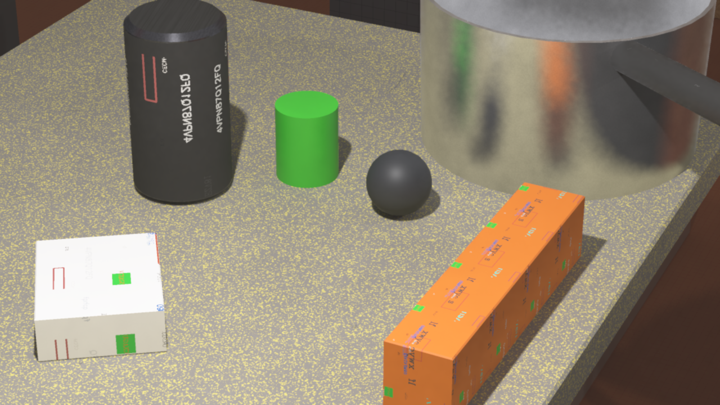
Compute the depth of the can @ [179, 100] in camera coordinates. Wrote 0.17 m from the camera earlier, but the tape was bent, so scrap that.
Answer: about 1.12 m
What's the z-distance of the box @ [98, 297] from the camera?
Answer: about 1.005 m
